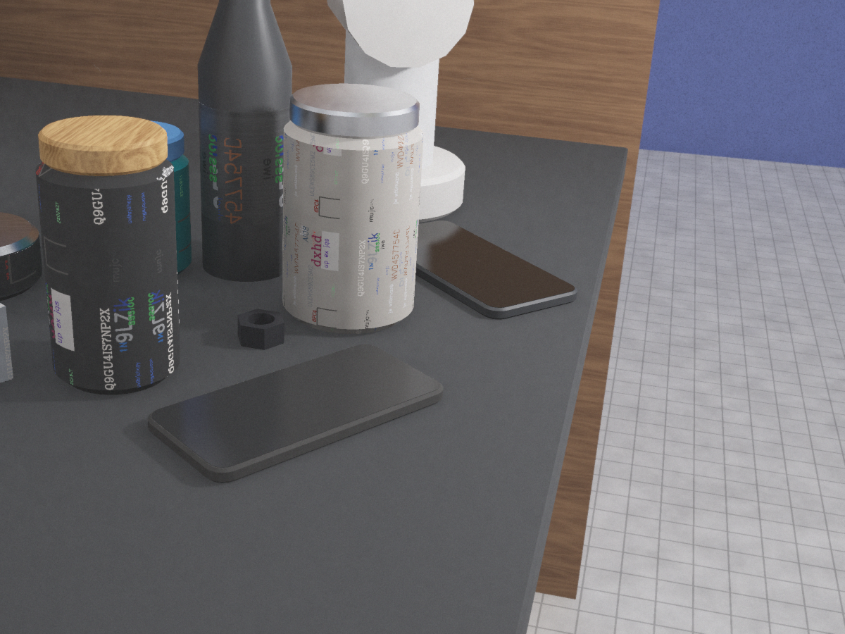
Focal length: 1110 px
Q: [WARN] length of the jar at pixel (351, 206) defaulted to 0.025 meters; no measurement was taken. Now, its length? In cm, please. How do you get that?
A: Depth ≈ 67.3 cm
Edge pixels: (346, 333), (355, 83)
Apparent span = √((355 − 346)² + (333 − 83)²) = 250 px
Physical span = depth × apparent span ÷ focal length = 67.3 × 250 ÷ 1110 = 15.2 cm
